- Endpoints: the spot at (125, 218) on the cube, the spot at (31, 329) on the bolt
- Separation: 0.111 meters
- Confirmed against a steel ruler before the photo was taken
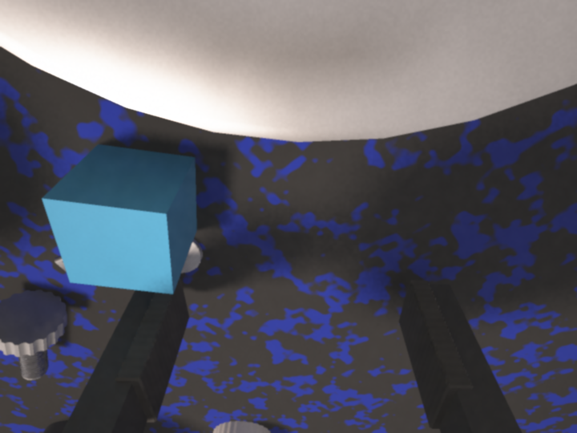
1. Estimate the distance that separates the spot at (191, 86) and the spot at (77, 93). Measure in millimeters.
It comes to 55 mm.
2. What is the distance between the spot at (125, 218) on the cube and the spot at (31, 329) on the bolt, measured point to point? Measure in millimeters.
It comes to 111 mm.
